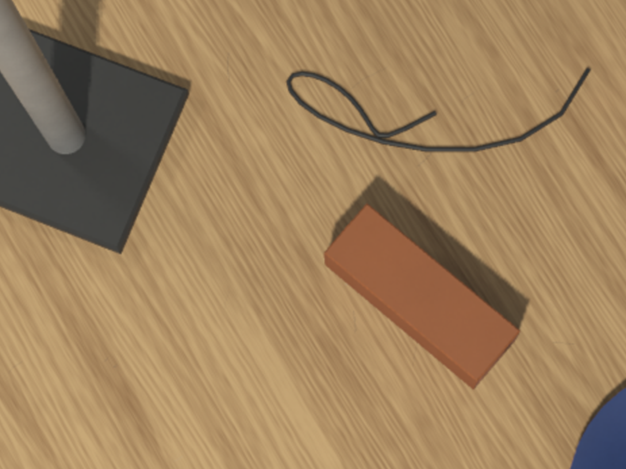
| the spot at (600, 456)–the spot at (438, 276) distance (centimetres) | 13.9 |
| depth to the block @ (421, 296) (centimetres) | 111.9 |
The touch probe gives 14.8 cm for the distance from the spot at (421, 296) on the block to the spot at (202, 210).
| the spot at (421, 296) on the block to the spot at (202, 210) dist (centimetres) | 14.8 |
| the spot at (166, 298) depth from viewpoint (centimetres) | 116.3 |
